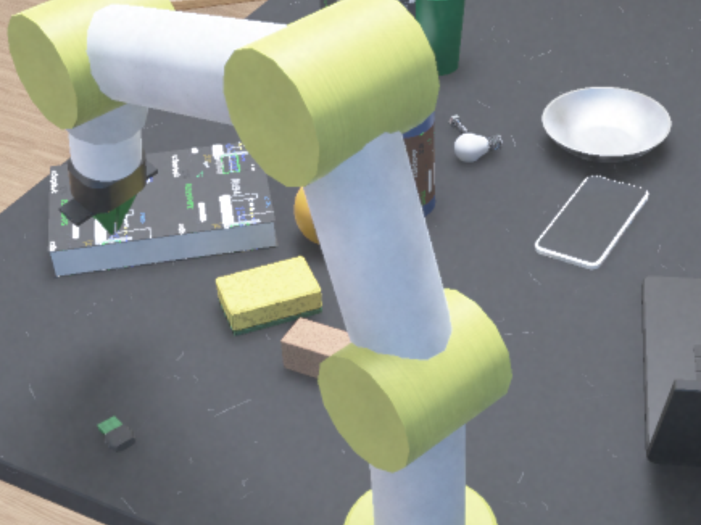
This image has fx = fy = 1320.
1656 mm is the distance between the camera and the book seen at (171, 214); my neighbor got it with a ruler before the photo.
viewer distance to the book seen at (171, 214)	1656 mm
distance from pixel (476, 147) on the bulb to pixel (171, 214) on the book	415 mm
